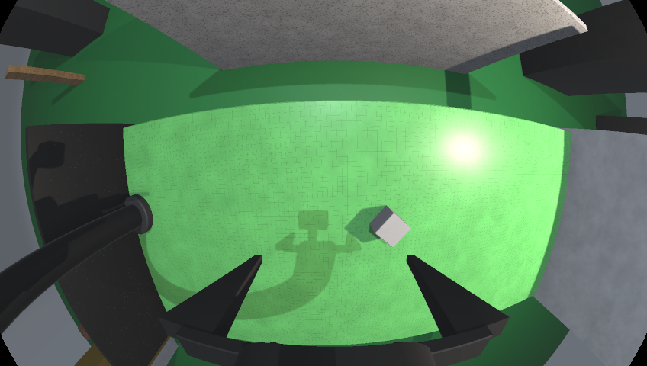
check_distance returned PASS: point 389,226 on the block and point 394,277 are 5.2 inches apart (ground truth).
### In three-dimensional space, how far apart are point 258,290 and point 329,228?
7.4 inches

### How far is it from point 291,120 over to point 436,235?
12.3 inches

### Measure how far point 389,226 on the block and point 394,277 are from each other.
5.2 inches

